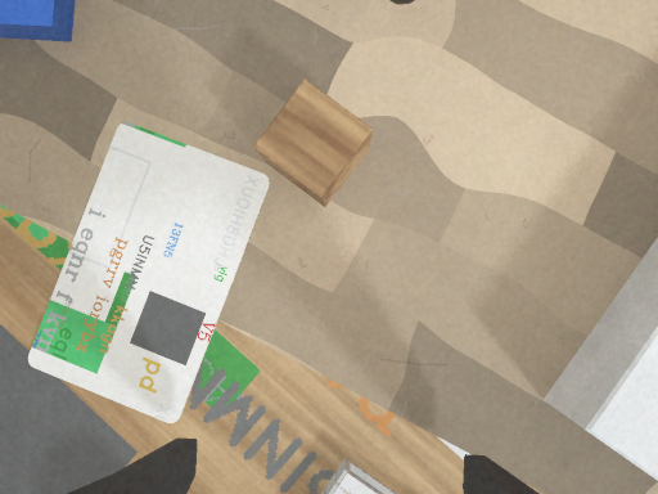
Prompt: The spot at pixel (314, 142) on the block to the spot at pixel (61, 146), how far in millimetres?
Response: 89 millimeters

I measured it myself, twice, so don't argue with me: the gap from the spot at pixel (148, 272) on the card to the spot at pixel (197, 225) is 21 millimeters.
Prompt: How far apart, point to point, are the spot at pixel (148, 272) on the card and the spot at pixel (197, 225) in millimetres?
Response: 21 millimeters

